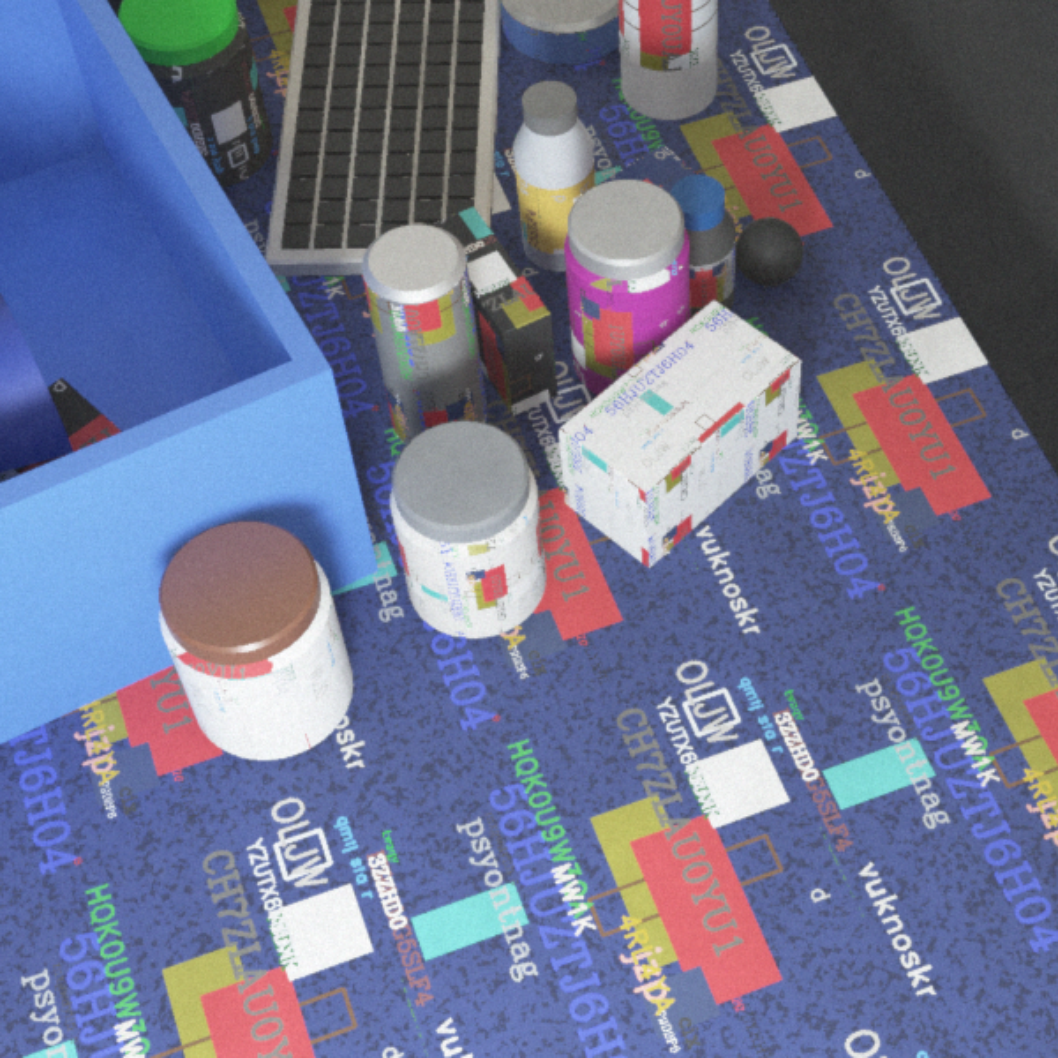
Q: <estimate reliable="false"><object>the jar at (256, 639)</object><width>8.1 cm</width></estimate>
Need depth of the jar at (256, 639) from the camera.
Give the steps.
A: True size ≈ 7.7 cm
Opposite edges: (174, 662), (335, 618)
Apparent size = √((335 − 174)² + (662 − 618)²) = 167 px
Focal length ≈ 2100 px
Depth = focal length × true size / apparent size = 2100 × 7.7 / 167 = 96.8 cm
